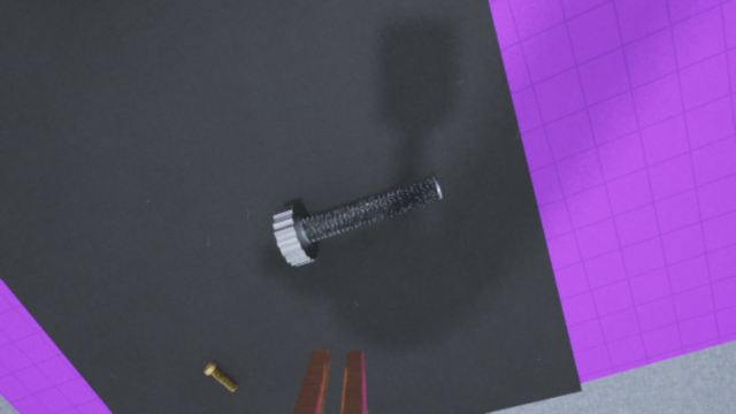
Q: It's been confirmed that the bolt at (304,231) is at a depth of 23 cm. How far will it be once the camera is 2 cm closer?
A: 21 cm
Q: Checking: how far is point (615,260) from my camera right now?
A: 26 cm
